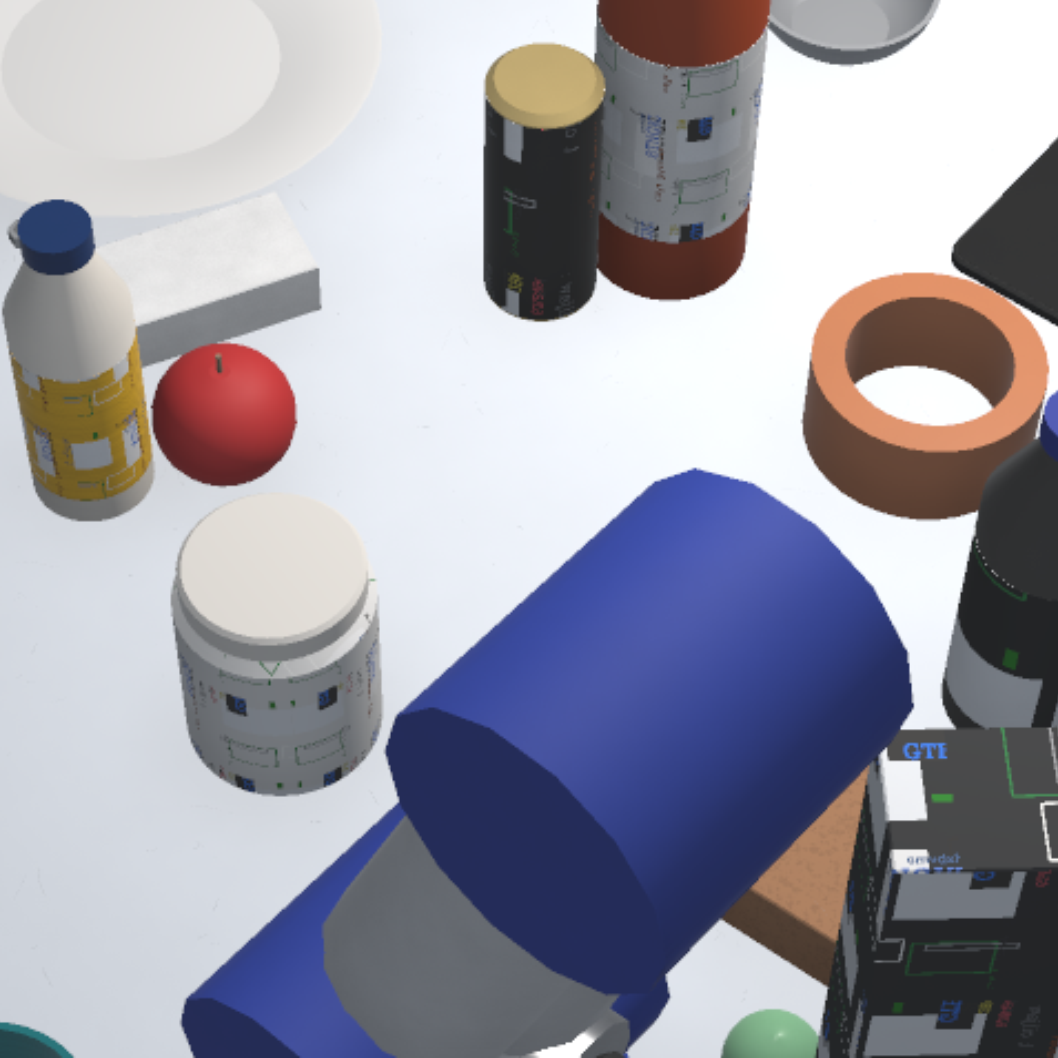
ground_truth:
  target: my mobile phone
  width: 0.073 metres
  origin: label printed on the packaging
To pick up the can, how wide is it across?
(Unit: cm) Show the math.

Distance from the camera ≈ 135.2 cm
Endpoints: (484, 181), (599, 181)
Size in pixels = 599 - 484 = 115 px
Focal length ≈ 3020 px
Actual size = distance from the camera × size in pixels / focal length = 135.2 × 115 / 3020 = 5.1 cm
